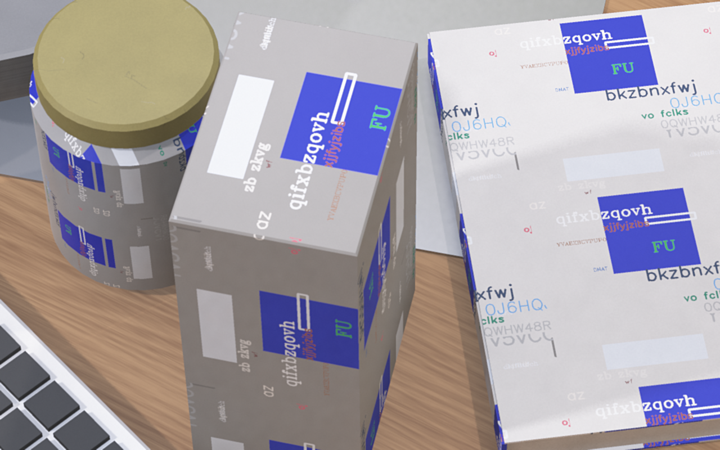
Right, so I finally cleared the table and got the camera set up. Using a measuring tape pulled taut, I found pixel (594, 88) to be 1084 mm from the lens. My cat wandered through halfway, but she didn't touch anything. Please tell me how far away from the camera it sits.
1084 mm.
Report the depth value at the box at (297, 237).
891 mm.
